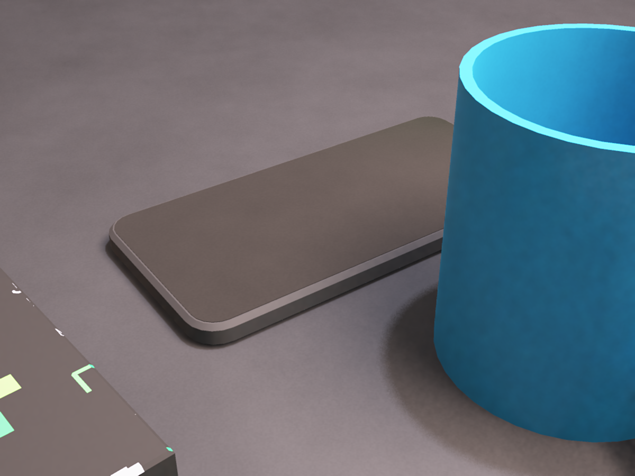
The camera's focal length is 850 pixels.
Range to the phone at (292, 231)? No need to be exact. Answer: Approx. 28 cm.
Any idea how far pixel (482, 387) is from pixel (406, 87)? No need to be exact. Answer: Approx. 21 cm.
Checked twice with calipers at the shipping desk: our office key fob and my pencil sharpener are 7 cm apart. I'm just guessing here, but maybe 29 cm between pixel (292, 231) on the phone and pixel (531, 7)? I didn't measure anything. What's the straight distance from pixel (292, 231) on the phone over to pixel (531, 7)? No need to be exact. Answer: Approx. 28 cm.
